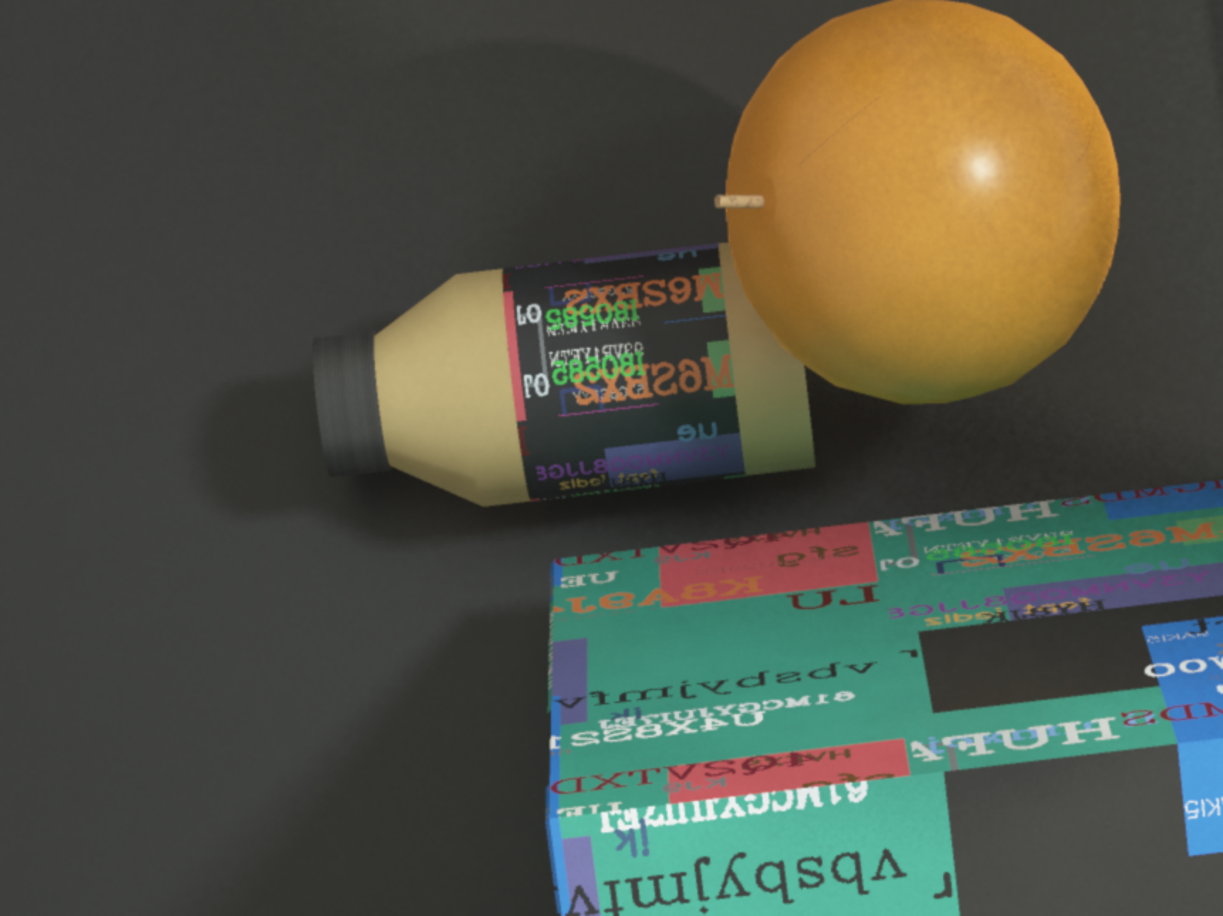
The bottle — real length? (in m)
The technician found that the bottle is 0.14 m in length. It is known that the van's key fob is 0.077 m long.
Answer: 0.14 m
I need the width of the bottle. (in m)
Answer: 0.069 m
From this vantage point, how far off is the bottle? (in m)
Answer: 1.652 m
